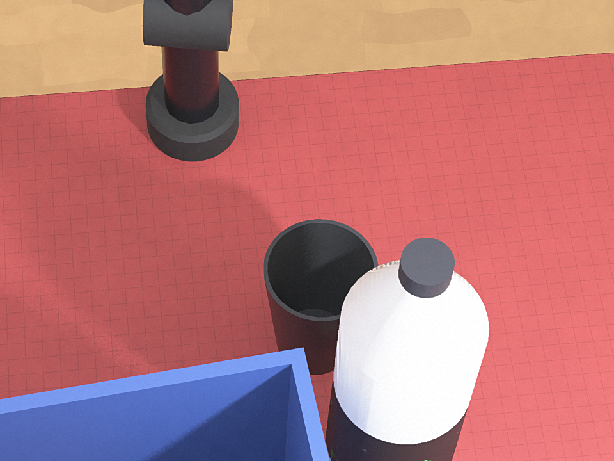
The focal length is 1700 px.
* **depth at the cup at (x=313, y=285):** 1.242 meters
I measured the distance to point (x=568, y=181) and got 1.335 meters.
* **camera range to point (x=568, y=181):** 1.335 meters
